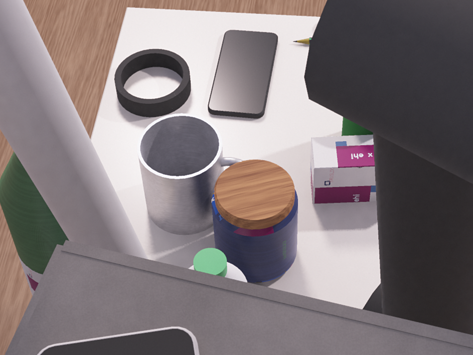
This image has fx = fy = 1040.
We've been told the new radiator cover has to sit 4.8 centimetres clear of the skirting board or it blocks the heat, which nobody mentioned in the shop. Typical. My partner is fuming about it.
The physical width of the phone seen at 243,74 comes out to 6.8 centimetres.
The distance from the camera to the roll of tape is 128.8 centimetres.
